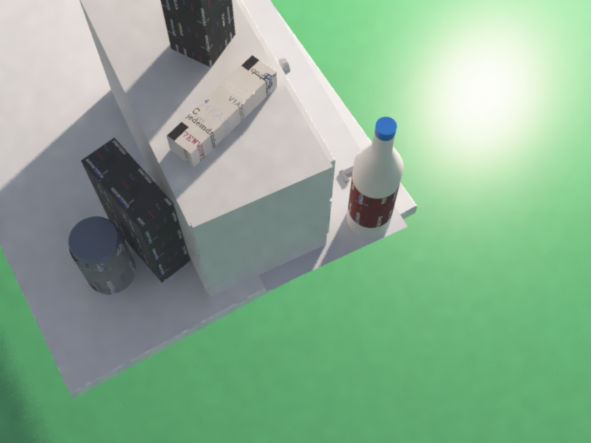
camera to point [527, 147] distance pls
About 223.3cm.
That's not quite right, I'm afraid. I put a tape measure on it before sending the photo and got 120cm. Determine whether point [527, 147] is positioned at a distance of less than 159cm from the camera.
Yes.
